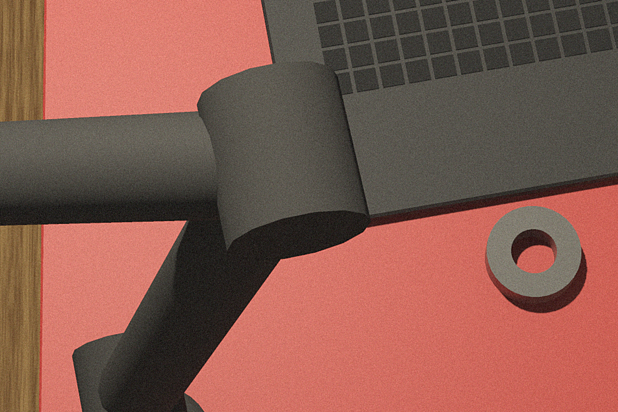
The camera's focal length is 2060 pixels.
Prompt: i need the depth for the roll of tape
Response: around 4.7 feet

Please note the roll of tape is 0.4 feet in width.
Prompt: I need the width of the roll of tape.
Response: 0.4 feet

